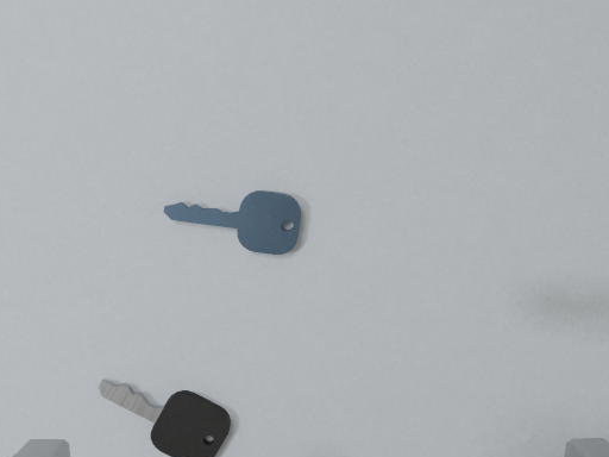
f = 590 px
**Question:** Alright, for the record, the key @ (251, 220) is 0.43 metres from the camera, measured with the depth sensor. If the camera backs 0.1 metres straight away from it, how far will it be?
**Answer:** 0.53 metres.

